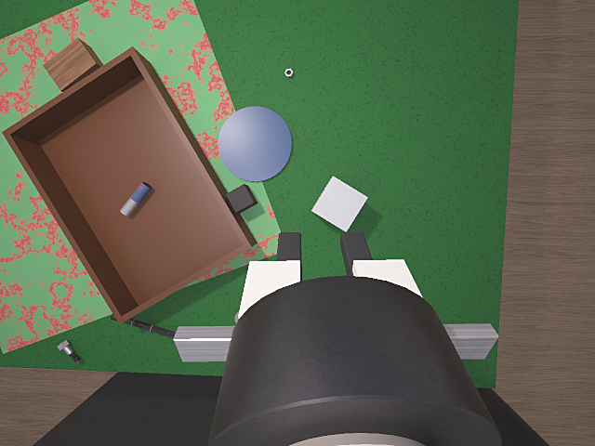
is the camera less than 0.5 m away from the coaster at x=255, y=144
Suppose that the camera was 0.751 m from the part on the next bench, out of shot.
Yes.

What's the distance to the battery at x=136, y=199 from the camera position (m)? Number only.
0.368

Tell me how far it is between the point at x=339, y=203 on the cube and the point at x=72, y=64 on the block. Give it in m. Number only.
0.387

